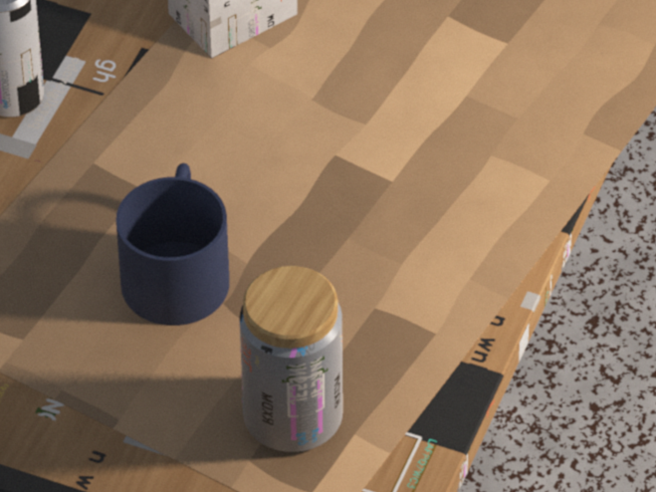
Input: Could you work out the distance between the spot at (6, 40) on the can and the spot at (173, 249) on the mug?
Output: 0.22m
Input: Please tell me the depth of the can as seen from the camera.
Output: 3.14m
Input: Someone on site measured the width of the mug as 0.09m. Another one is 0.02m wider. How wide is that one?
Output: 0.11m
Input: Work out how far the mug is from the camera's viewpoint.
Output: 3.28m
